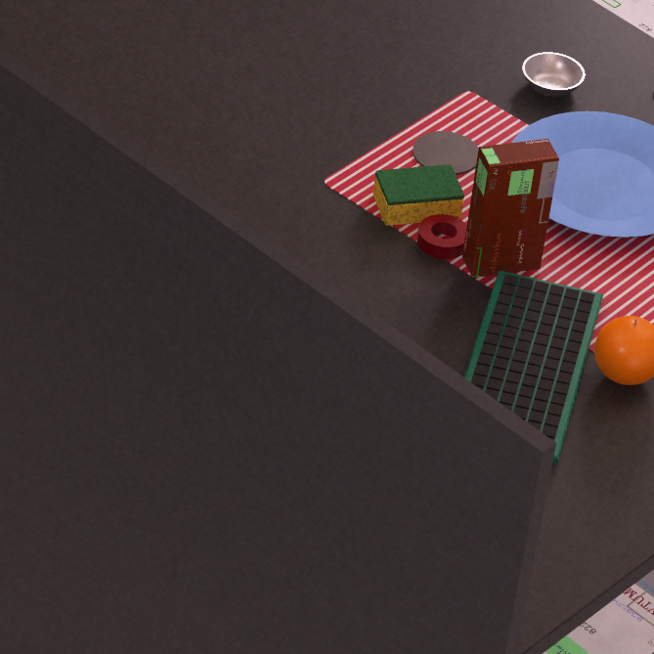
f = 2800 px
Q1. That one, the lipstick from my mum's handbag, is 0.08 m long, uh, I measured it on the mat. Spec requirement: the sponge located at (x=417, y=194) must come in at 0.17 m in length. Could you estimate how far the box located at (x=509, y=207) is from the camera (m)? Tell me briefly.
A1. I'd say 3.33 m.

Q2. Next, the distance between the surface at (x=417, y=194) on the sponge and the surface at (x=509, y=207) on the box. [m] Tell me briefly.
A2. 0.15 m

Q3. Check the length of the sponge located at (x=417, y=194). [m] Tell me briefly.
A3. It's 0.11 m long.

